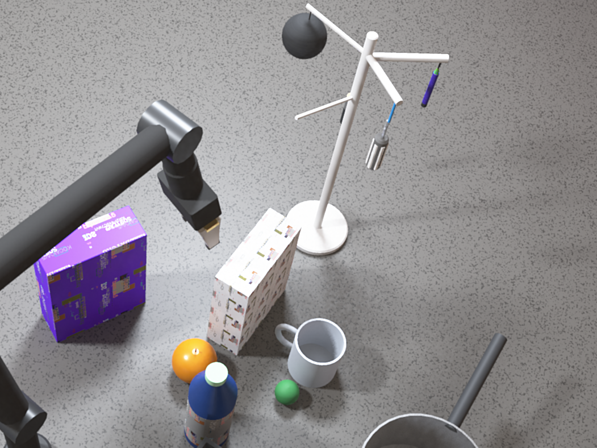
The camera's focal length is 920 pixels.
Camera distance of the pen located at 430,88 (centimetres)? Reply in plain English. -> Approximately 137.8 cm.
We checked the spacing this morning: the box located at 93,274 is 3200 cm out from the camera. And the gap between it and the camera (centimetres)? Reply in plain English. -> Roughly 137.7 cm. The 3200 cm figure must have the wrong number or unit.
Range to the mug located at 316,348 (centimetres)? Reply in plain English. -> Depth: 154.1 cm.
